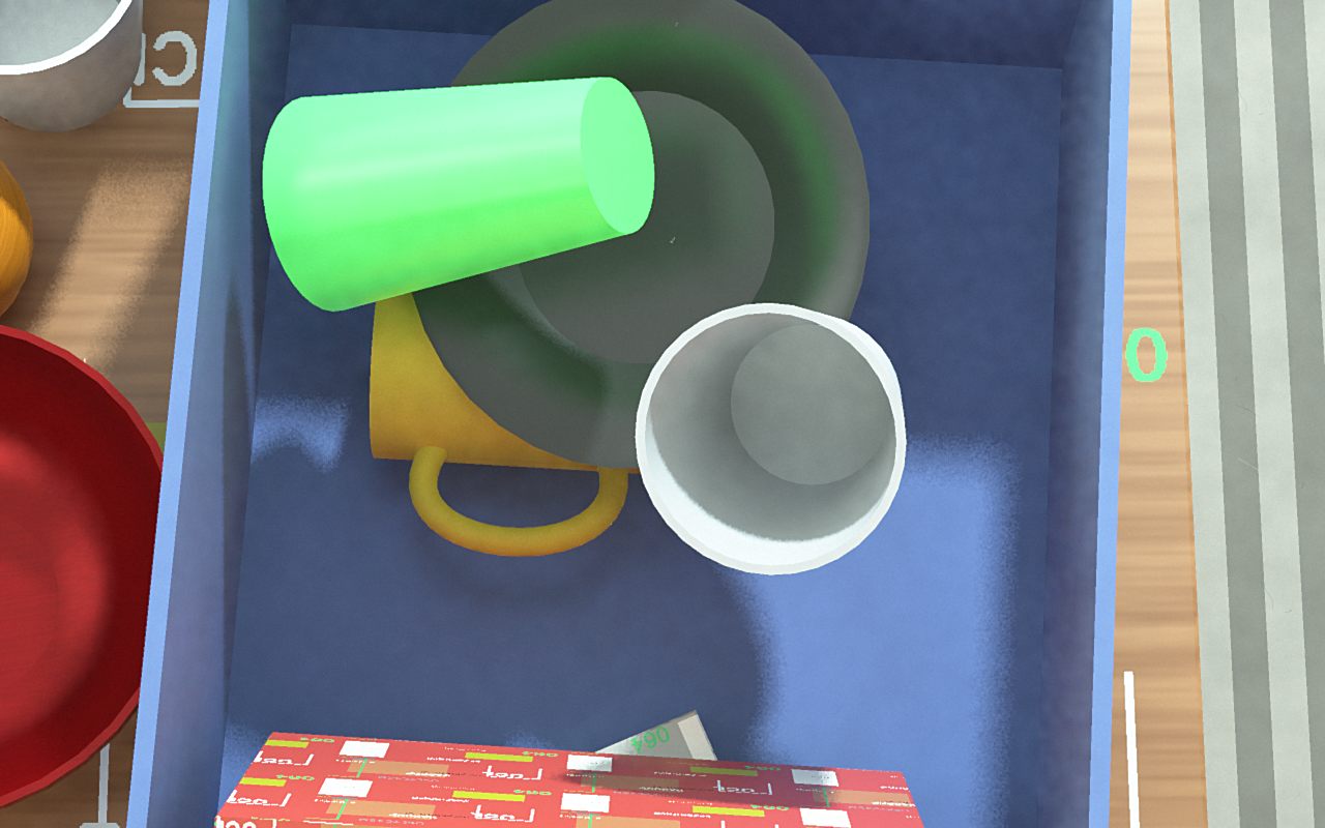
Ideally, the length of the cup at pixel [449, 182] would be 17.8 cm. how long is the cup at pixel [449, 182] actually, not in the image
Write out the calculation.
Distance ≈ 121.0 cm
Opposite edges: (265, 207), (653, 181)
Size in the image = √((653 − 265)² + (207 − 181)²) = 389 px
Focal length ≈ 3690 px
Physical size = distance × size in the image / focal length = 121.0 × 389 / 3690 = 12.8 cm
